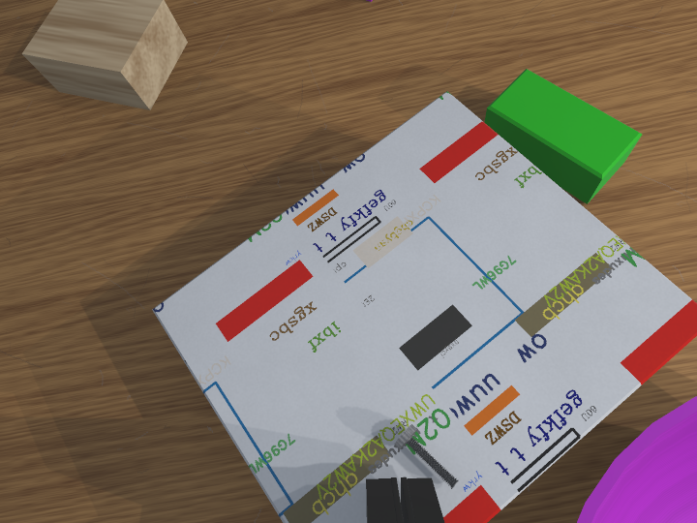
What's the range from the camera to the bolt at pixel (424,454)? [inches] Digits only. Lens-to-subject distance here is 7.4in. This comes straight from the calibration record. 7.4
